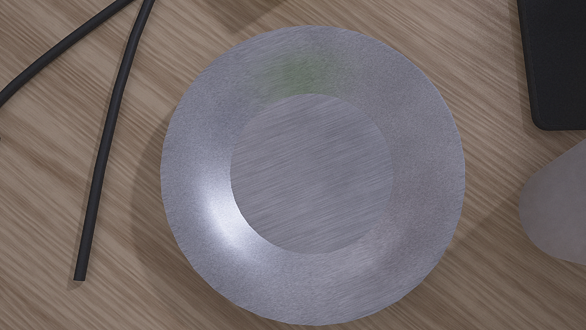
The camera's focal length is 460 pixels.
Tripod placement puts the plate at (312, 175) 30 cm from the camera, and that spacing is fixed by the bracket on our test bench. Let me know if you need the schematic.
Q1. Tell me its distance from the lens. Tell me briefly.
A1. 30 cm, going by the figure you gave.

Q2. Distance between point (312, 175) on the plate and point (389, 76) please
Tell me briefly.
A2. 8.1 cm

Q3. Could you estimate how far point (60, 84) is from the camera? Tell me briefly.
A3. 31.7 cm.

